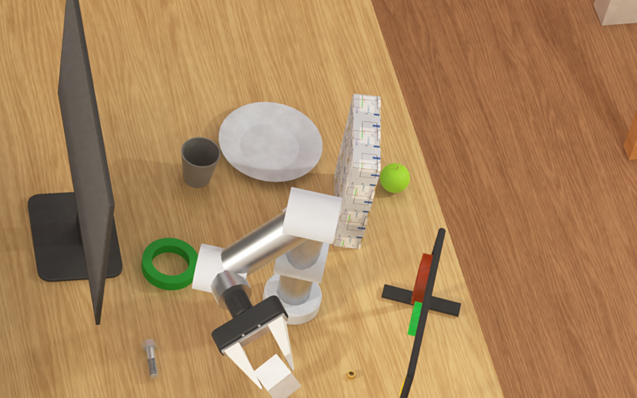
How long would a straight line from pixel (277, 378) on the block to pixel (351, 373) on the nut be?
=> 0.43 metres
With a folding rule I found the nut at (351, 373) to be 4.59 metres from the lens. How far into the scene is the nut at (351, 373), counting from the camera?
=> 4.59 metres
